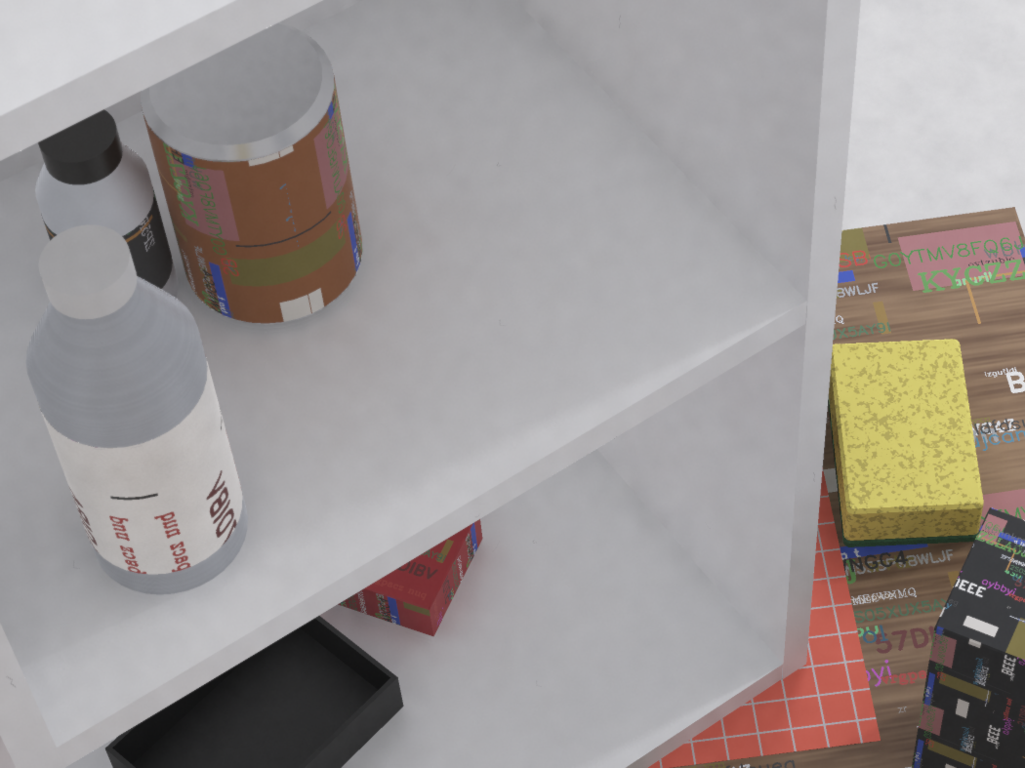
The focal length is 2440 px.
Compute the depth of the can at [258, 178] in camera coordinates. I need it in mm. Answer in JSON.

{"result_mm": 924}

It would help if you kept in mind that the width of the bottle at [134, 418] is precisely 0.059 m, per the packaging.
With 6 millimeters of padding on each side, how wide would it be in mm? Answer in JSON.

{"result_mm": 71}

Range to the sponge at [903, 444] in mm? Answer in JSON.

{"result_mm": 1318}

